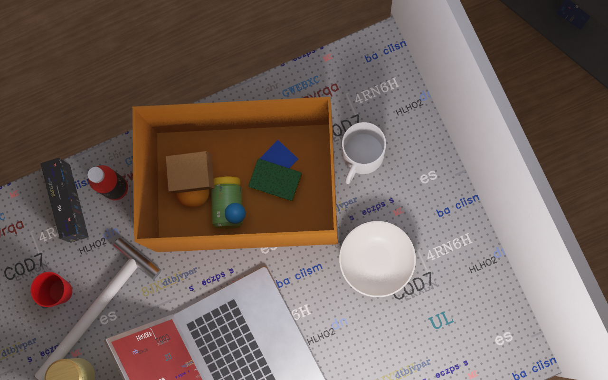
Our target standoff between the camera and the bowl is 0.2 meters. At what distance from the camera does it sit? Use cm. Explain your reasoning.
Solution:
Actual size ≈ 15.5 cm
Opposite edges: (339, 259), (415, 259)
Apparent size = 415 - 339 = 76 px
Focal length ≈ 970 px
Distance from the camera = focal length * actual size / apparent size = 970 * 15.5 / 76 = 197.8 cm
